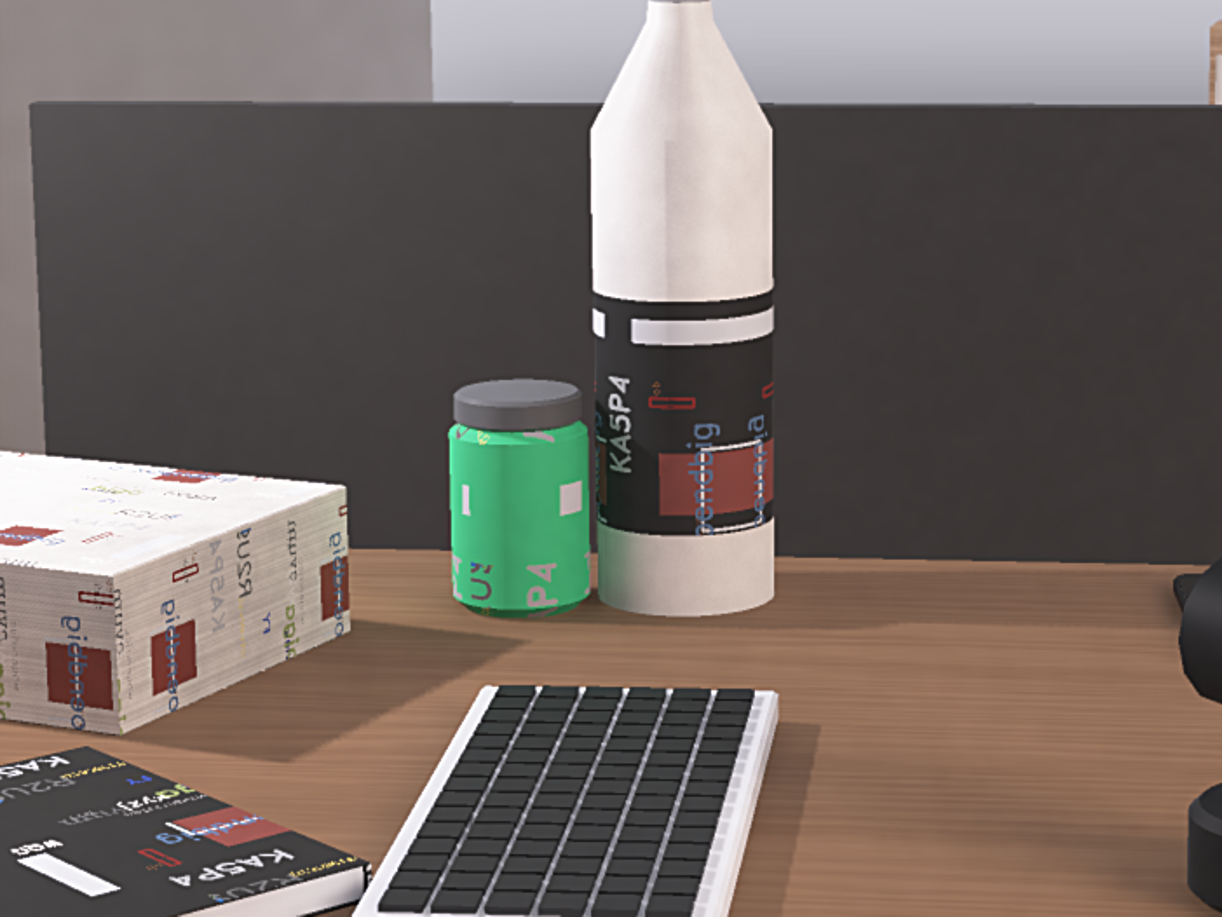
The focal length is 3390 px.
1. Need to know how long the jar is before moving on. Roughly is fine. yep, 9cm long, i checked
9cm
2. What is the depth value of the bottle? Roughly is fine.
About 126cm
